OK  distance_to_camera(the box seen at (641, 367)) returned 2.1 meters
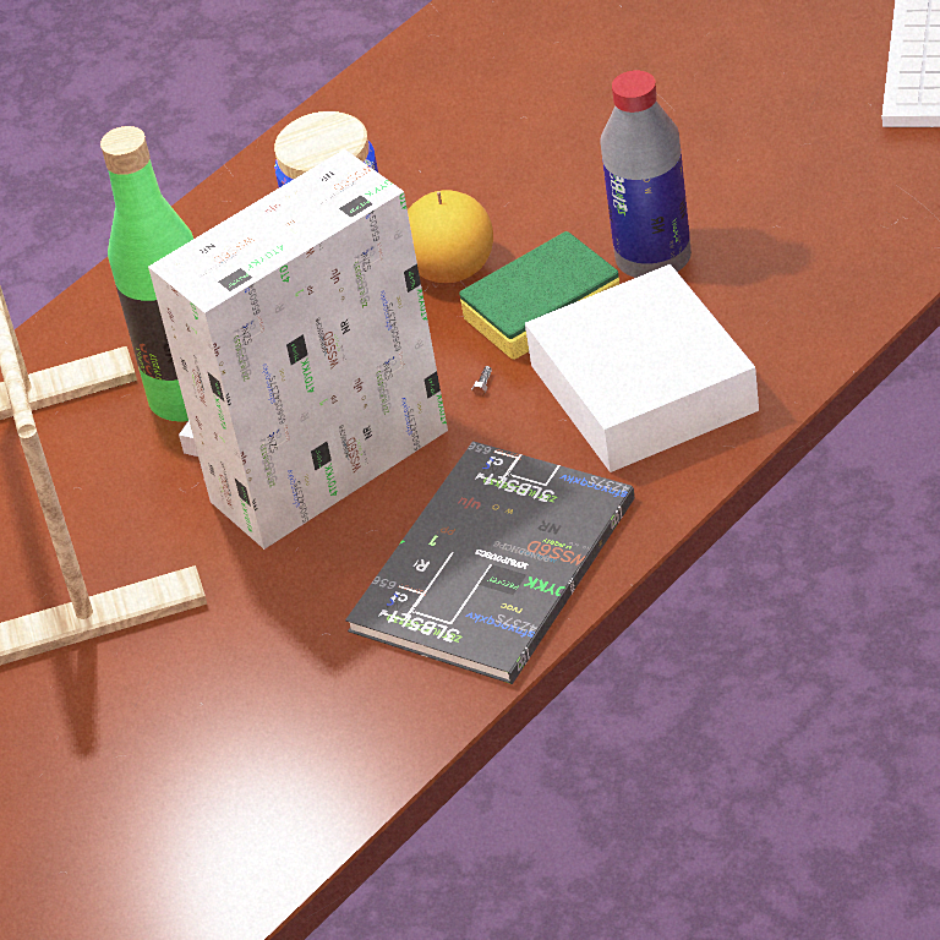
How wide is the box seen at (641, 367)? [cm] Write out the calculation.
Depth ≈ 210.0 cm (from the question)
Opposite edges: (558, 401), (726, 332)
Apparent span = √((726 − 558)² + (401 − 332)²) = 182 px
Focal length ≈ 3090 px
Physical span = depth × apparent span ÷ focal length = 210.0 × 182 ÷ 3090 = 12.4 cm
